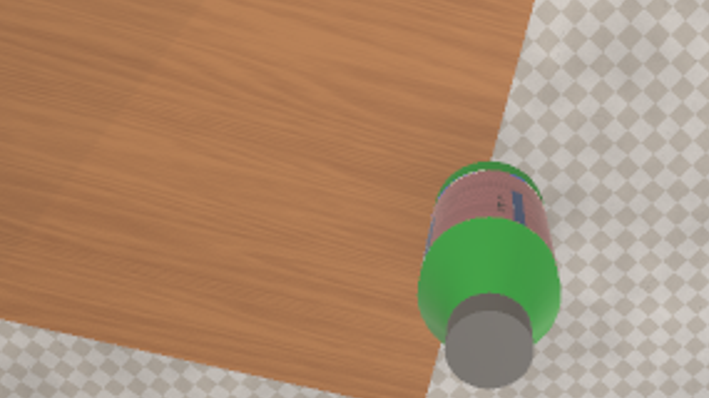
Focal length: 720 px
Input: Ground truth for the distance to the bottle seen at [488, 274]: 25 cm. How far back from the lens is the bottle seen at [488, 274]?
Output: The camera is separated from the bottle seen at [488, 274] by 25 cm.
